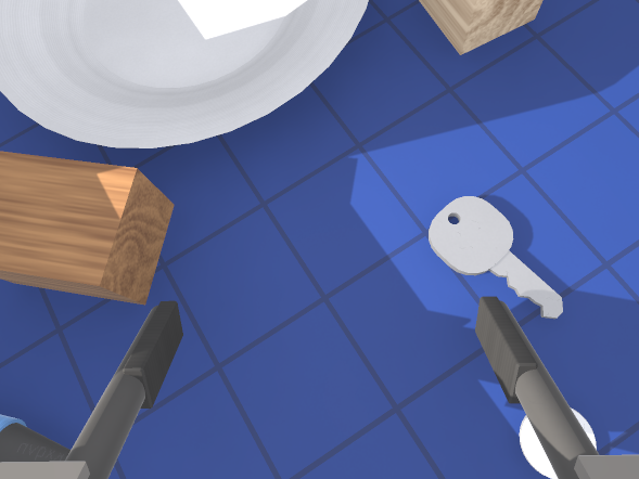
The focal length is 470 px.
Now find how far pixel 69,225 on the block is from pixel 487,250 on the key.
12.4 cm

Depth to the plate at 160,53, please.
18.2 cm

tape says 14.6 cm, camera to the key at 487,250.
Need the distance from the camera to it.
14.6 cm

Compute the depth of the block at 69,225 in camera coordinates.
13.4 cm

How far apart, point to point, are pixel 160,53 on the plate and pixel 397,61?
9 cm

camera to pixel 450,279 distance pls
14.7 cm

